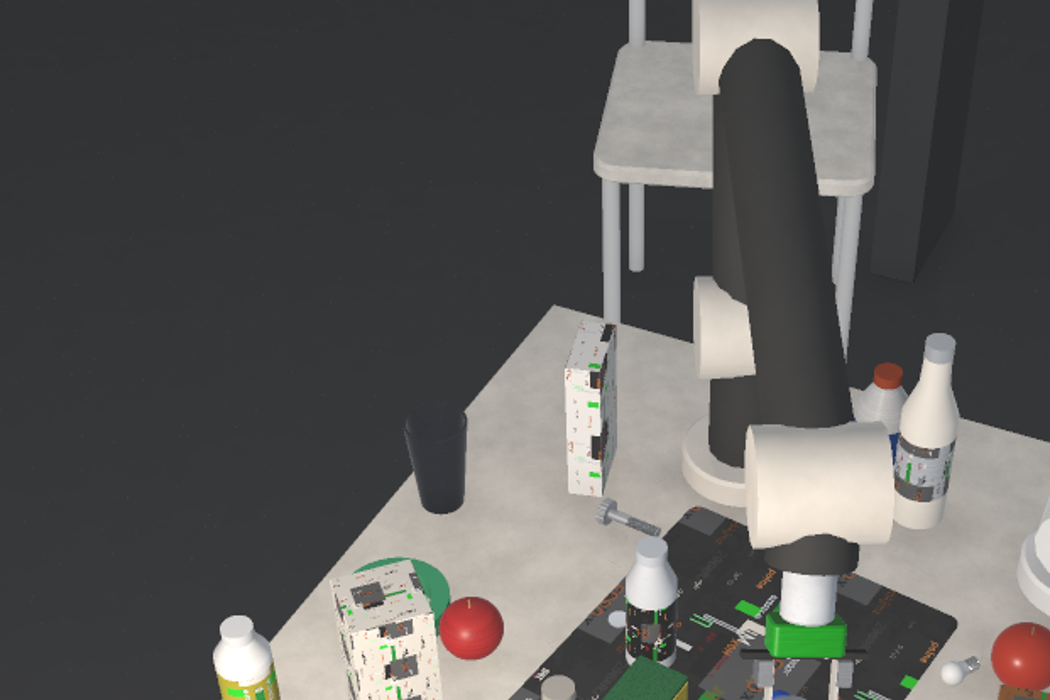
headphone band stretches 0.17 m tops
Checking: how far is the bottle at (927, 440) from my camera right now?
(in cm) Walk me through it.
Physical span: about 5.9 cm
Opposite edges: (899, 427), (956, 435)
Span in the image = sqrt((956 - 899)^2 + (435 - 427)^2) = 58 px
Focal length: about 1780 px
Depth = focal length * physical span / span in the image = 1780 * 5.9 / 58 = 181.1 cm
